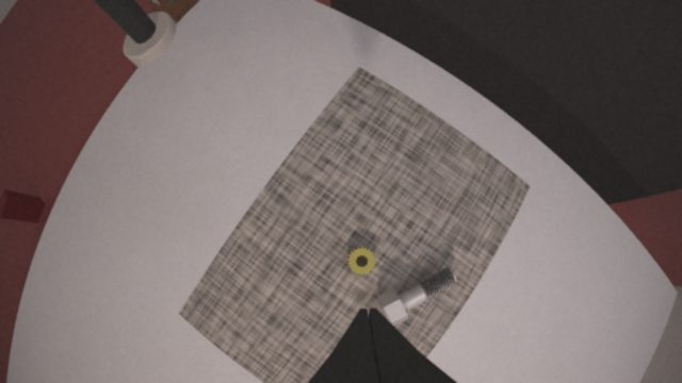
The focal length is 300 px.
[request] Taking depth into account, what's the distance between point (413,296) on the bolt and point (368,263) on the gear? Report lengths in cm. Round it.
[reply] 6
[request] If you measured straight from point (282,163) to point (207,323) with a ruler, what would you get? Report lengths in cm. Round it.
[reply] 20
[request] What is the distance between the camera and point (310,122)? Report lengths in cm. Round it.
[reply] 33
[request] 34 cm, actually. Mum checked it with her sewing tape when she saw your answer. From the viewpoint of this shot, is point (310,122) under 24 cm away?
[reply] No.
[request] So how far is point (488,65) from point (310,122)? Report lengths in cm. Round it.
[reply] 51
